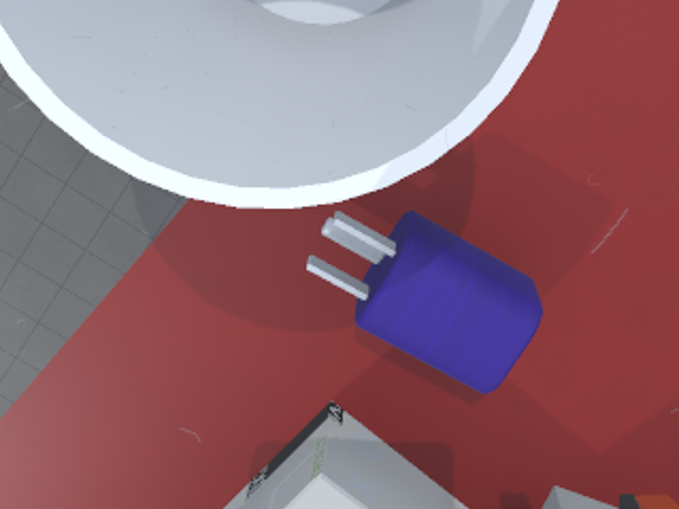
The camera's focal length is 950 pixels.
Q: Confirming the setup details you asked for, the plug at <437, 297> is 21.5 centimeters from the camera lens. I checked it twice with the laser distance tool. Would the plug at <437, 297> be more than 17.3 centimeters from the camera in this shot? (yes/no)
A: yes
